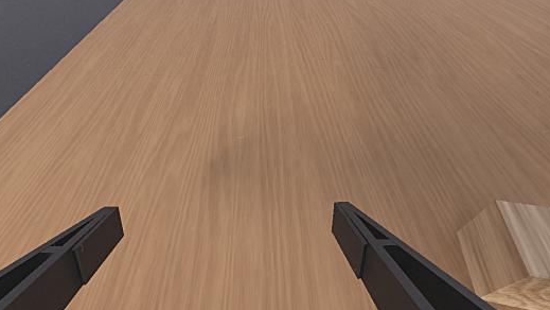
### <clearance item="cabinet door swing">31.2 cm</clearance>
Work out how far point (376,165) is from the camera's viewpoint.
approximately 17.9 cm

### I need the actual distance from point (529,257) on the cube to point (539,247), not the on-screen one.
approximately 0.7 cm

